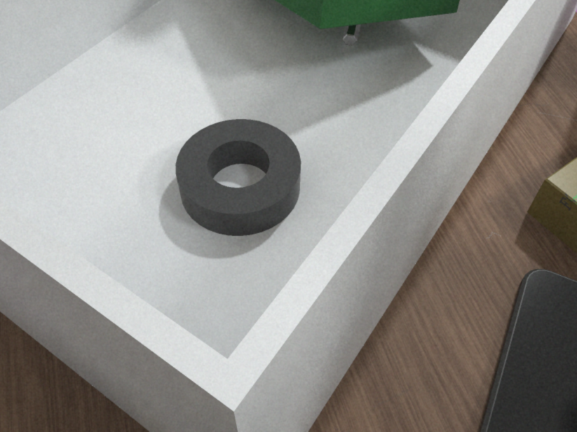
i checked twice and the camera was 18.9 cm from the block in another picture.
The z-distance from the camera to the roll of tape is 28.5 cm.
